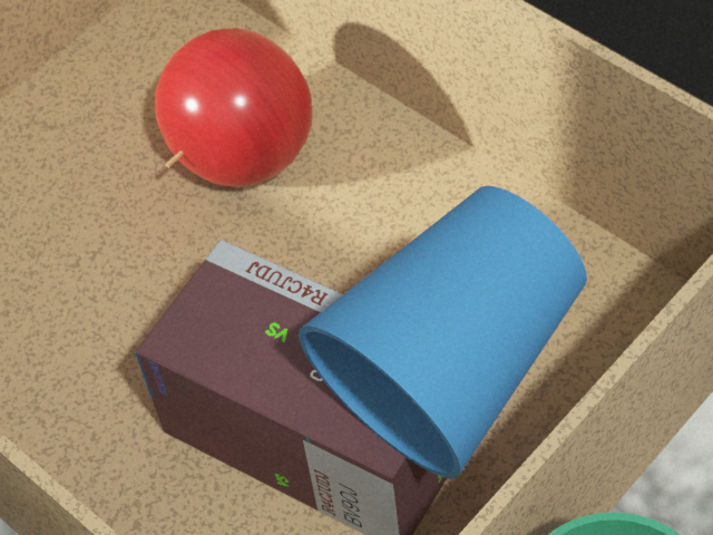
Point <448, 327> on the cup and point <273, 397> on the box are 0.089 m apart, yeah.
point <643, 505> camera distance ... 0.564 m.
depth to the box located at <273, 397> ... 0.53 m.
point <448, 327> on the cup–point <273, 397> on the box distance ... 0.089 m.
